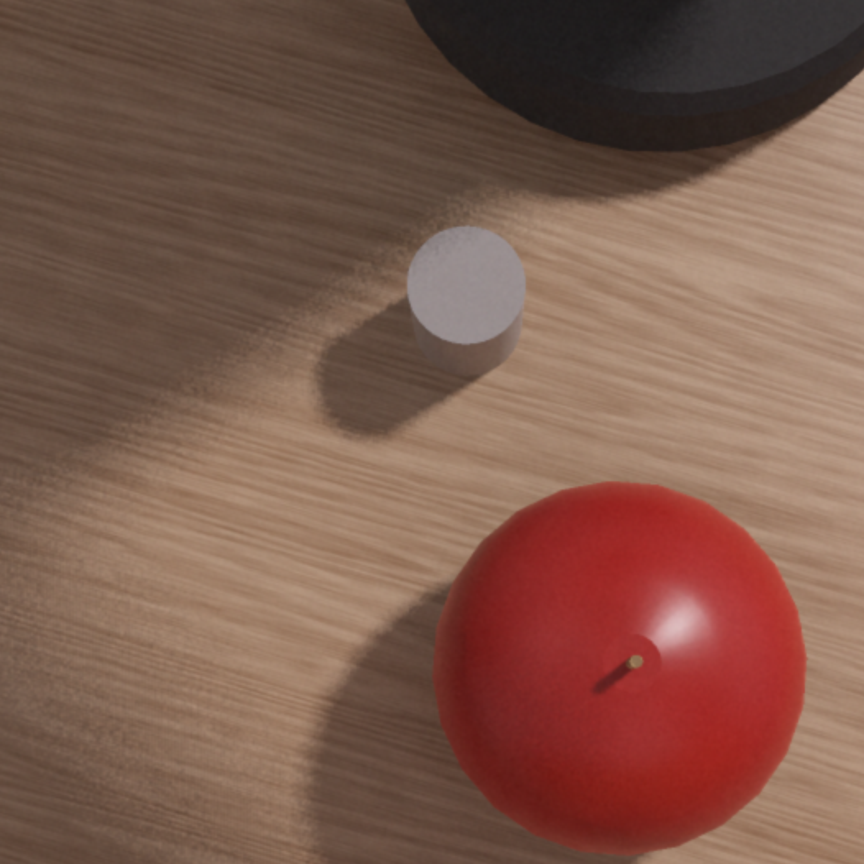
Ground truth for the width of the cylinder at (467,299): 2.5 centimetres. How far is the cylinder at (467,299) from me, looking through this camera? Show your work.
Real size: about 2.5 cm (your figure)
Edges: (409, 301), (523, 301)
Size in the image = 523 - 409 = 114 px
Focal length: about 1810 px
Distance = focal length * real size / size in the image = 1810 * 2.5 / 114 = 39.7 cm
